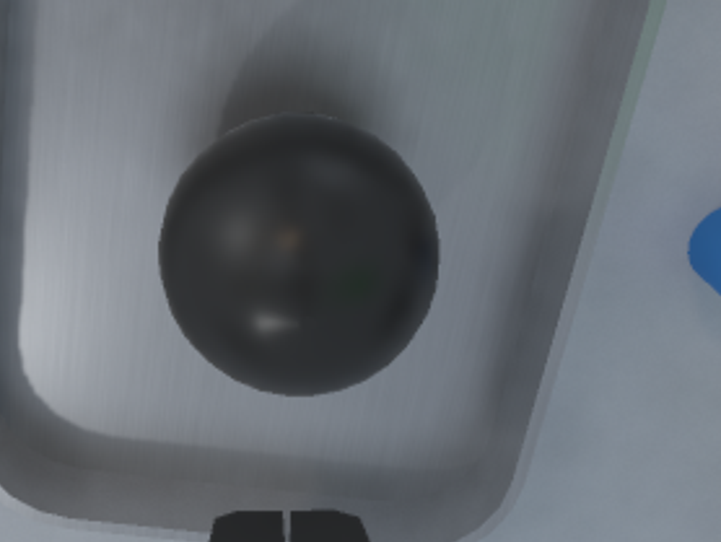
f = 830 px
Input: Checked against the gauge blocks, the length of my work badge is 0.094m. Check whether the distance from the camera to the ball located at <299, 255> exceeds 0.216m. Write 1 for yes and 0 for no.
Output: 0
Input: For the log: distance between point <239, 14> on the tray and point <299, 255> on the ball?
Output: Around 0.064m
